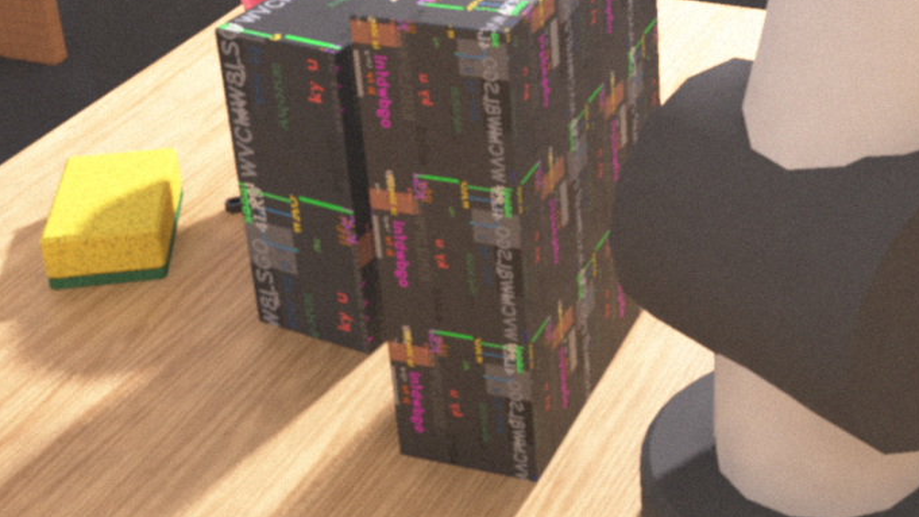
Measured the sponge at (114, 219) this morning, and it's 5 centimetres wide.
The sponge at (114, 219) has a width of 5 centimetres.
